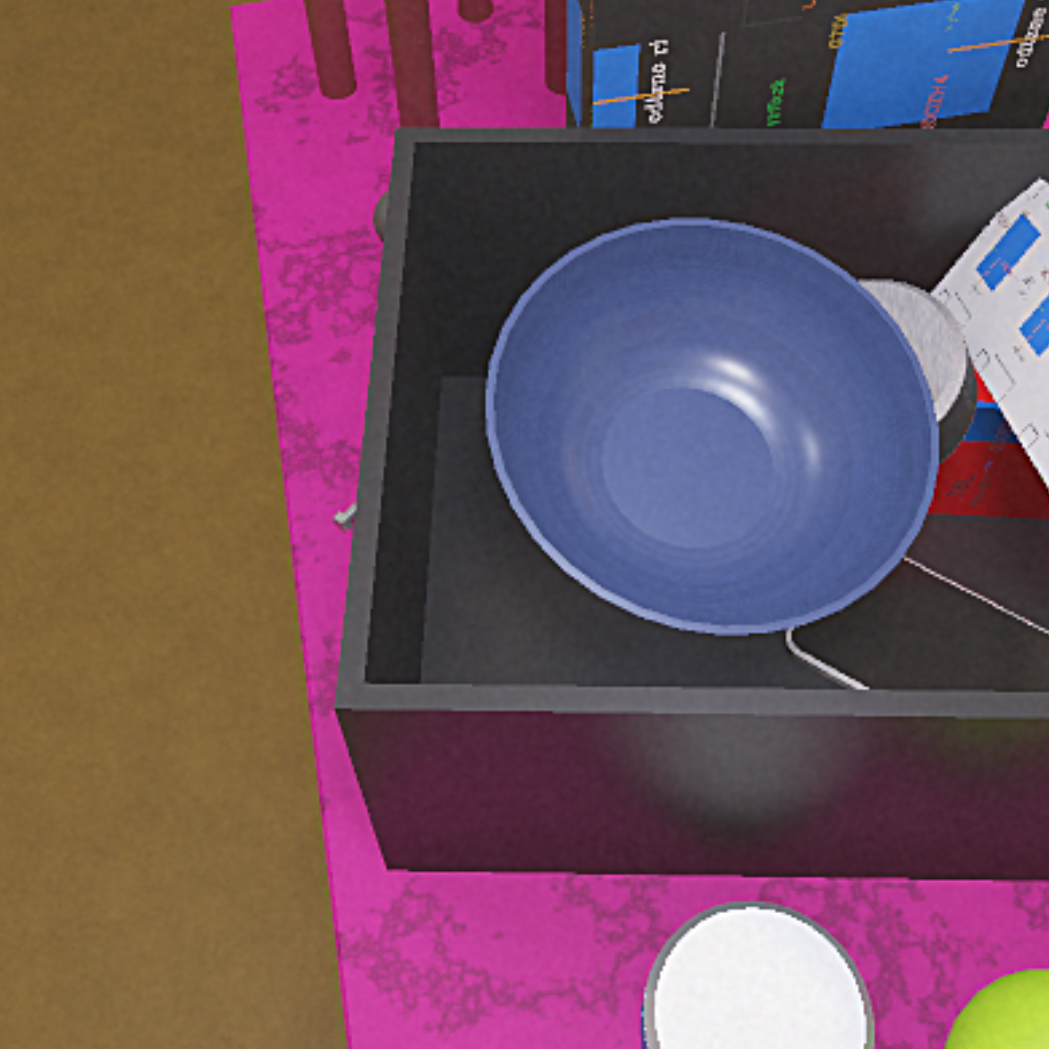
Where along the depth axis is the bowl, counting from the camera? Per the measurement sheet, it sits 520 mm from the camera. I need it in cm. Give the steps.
Depth = 52.0 cm (from the question)
No estimate is needed, so the answer is 52.0 cm.
